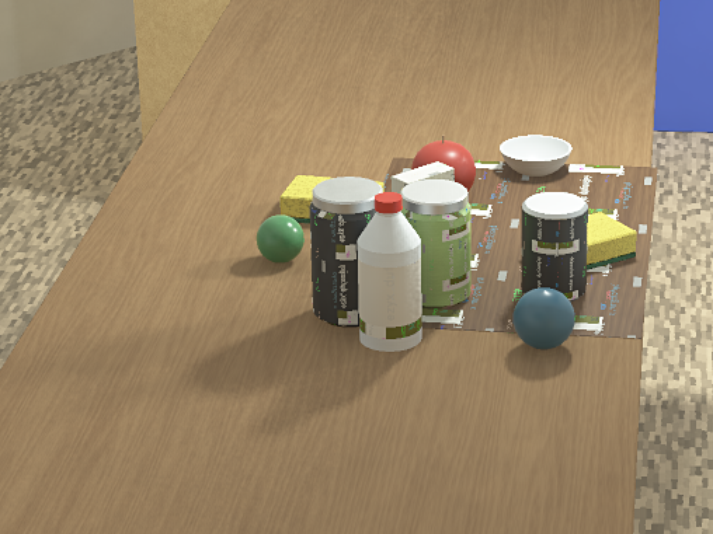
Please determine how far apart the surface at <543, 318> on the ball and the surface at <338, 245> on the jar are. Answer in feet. Approximately 0.8ft.
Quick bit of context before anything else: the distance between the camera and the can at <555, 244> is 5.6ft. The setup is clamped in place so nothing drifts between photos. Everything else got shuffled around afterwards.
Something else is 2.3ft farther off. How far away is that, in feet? 7.9ft.
